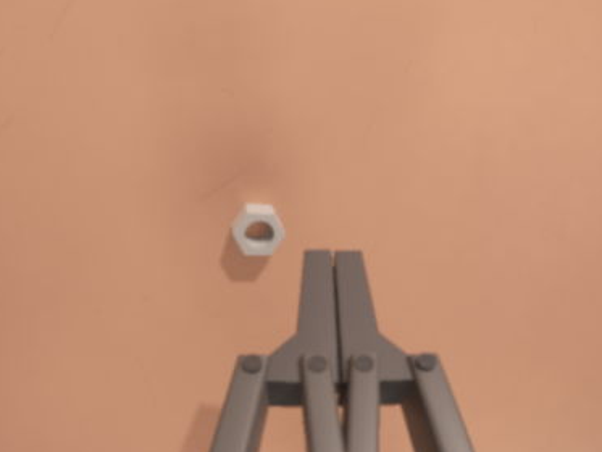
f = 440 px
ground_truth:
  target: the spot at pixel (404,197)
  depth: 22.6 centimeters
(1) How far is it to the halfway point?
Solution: 11.3 centimeters
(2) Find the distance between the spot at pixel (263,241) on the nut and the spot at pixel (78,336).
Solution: 12.1 centimeters
